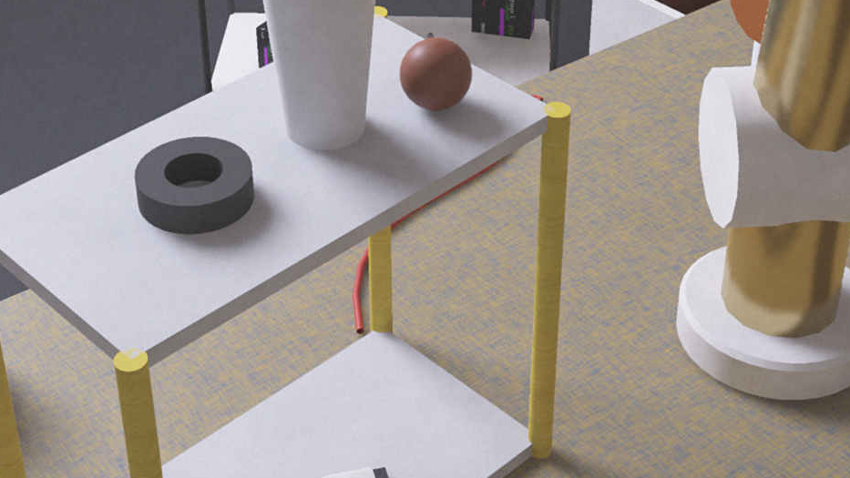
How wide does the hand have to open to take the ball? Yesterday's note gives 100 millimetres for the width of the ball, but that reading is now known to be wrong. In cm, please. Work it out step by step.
Depth ≈ 93.1 cm
Endpoints: (399, 73), (471, 73)
Span in the image = 471 − 399 = 72 px
Focal length ≈ 1610 px
True span = depth × span in the image ÷ focal length = 93.1 × 72 ÷ 1610 = 4.2 cm
